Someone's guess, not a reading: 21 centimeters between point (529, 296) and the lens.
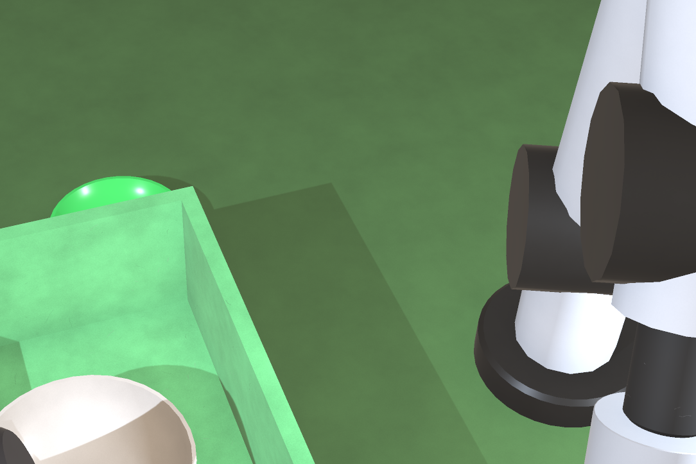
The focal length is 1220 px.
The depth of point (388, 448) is 95 centimeters.
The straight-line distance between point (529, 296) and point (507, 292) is 8 centimeters.
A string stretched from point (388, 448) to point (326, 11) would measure 58 centimeters.
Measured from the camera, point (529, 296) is 95 centimeters away.
